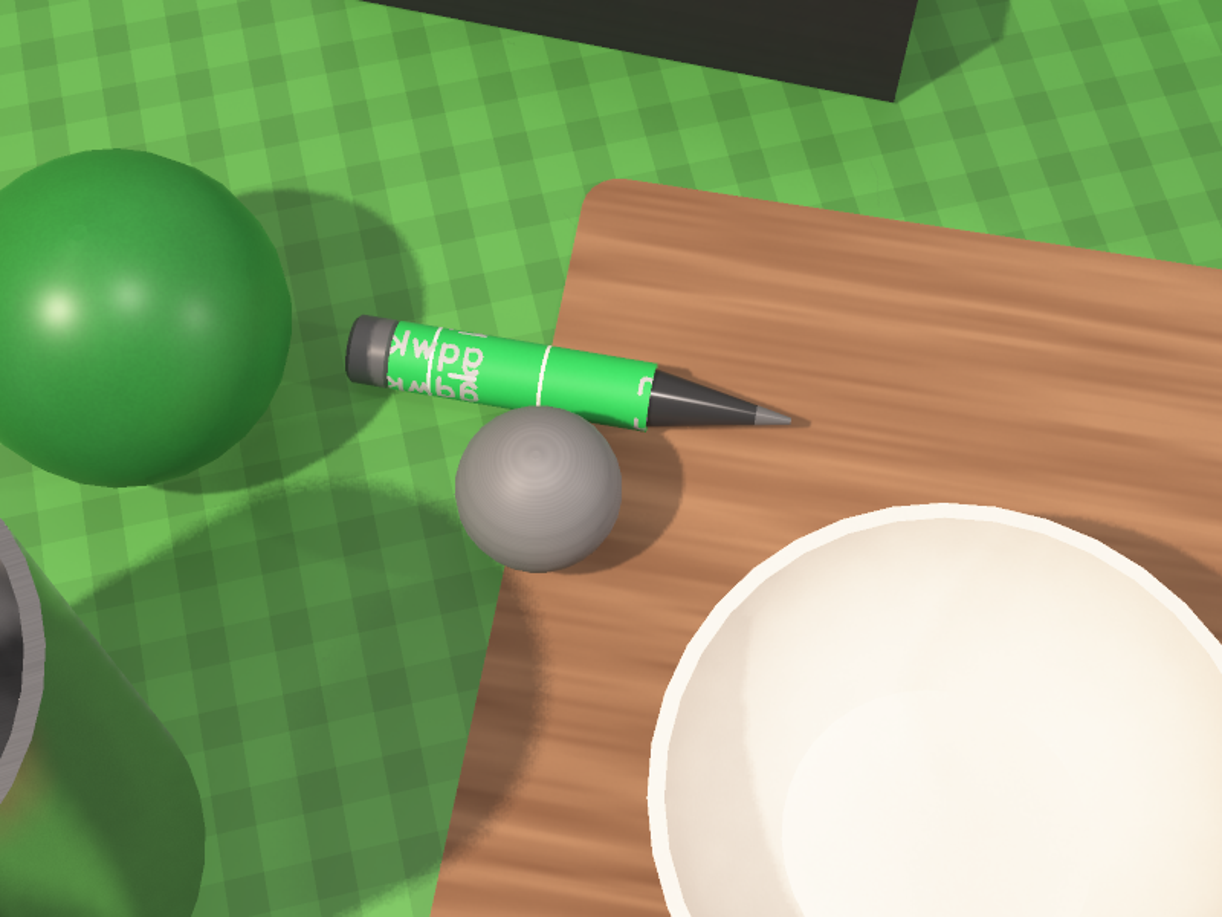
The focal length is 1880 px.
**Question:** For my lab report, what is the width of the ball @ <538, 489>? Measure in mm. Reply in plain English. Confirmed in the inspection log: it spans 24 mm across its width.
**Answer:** I'll go with the given 24 mm.

